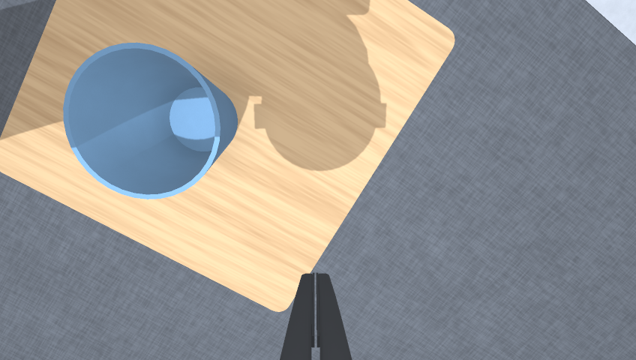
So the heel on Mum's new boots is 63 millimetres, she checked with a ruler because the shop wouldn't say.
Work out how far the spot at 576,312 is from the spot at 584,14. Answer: 294 millimetres
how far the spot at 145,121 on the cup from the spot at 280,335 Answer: 247 millimetres
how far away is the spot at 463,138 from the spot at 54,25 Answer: 373 millimetres
